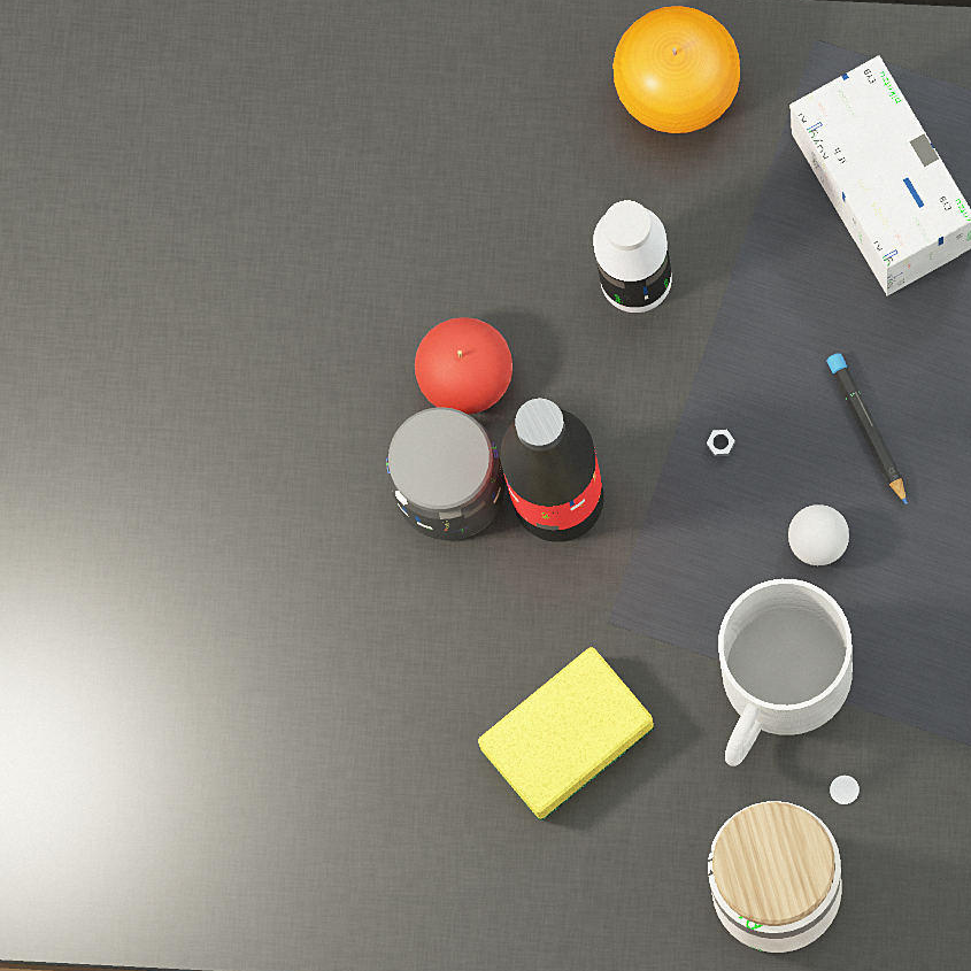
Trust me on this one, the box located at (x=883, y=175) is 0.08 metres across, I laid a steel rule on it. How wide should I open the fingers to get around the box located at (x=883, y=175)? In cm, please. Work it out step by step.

Actual span ≈ 8.0 cm (your figure)
So the width is 8.0 cm.
